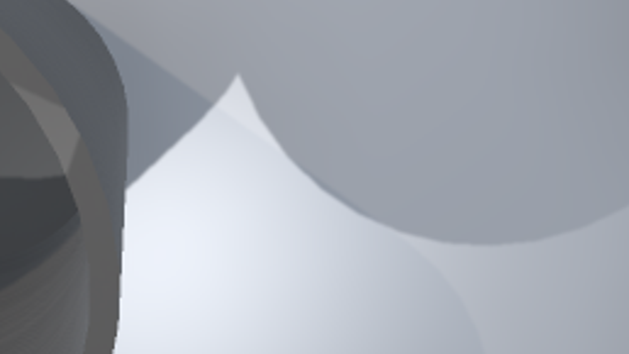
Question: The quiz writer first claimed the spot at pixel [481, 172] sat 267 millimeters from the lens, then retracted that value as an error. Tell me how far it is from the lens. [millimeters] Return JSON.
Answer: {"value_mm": 221}

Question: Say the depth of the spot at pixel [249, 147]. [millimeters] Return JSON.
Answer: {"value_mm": 220}

